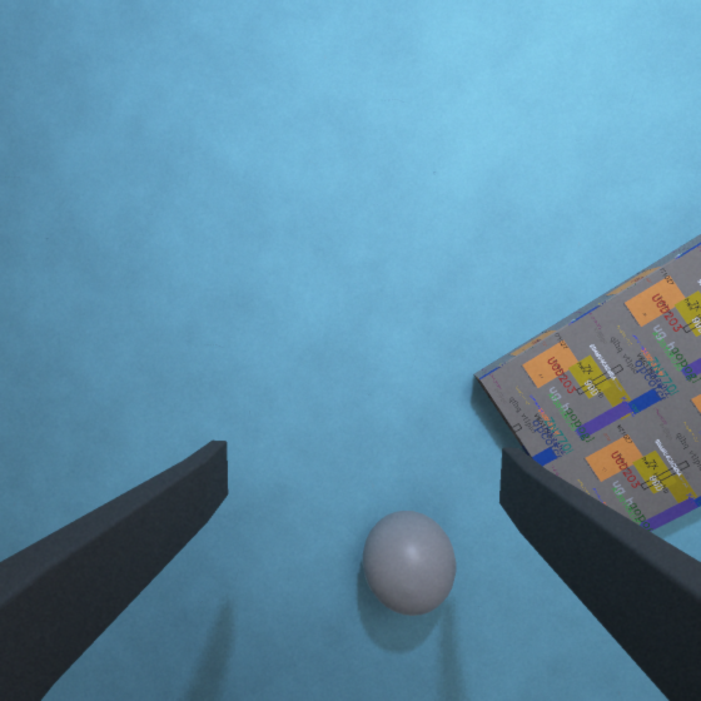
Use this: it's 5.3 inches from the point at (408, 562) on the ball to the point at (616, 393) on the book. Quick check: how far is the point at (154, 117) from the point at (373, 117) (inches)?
5.5
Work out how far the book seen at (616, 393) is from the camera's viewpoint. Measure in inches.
7.8
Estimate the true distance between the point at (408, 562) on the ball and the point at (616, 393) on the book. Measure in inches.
5.3
